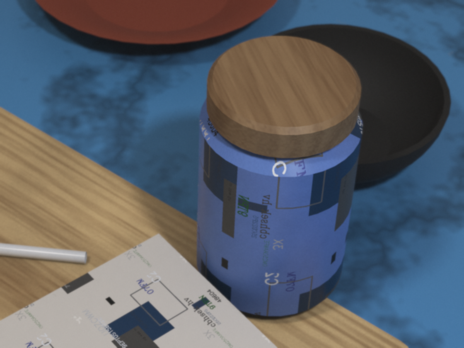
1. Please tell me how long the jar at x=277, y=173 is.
11.3 cm
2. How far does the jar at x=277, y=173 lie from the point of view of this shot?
43.2 cm
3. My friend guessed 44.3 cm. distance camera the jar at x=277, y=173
43.2 cm
